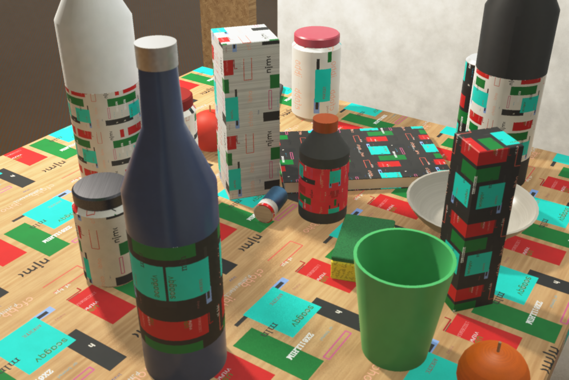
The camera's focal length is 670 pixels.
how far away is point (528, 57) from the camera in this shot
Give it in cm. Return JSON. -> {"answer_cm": 80.1}
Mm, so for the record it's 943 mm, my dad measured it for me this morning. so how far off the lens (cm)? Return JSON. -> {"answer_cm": 94.3}
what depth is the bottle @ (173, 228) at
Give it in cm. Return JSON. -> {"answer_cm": 59.9}
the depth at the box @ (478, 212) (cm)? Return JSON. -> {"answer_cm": 73.2}
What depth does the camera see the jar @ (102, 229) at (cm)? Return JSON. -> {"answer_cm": 78.9}
